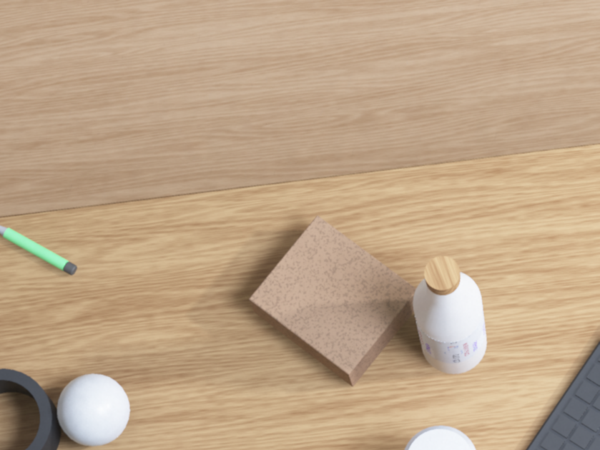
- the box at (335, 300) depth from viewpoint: 2.52 m.
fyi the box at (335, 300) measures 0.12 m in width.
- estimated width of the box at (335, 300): 0.12 m.
